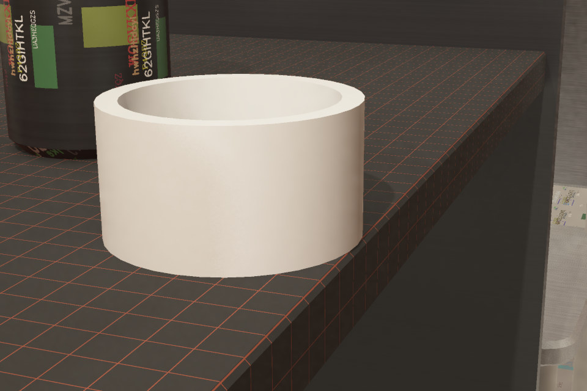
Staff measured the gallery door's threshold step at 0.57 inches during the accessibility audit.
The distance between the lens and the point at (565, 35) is 52.8 inches.
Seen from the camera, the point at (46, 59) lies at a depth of 17 inches.
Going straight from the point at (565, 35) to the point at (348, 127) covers 43.3 inches.
